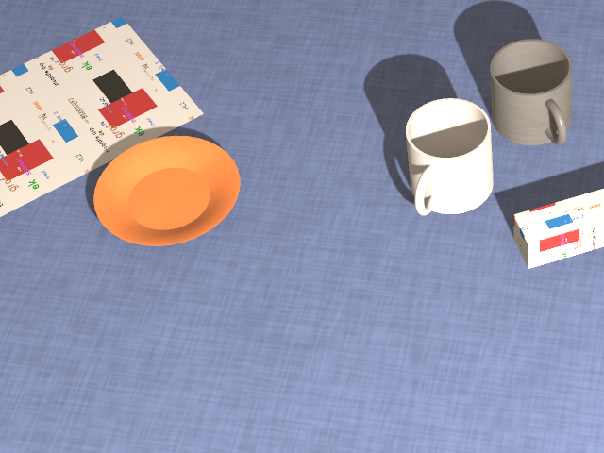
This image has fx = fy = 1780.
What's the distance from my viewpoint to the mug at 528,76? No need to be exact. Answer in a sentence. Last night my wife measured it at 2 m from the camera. Seen from the camera, the mug at 528,76 lies at a depth of 2 m.
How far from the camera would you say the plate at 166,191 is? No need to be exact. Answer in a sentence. Measured from the camera, the plate at 166,191 is 2 m away.
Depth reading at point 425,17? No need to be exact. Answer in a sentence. Point 425,17 is at a depth of 2.1 m.
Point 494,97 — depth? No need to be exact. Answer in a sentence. The depth of point 494,97 is 1.9 m.
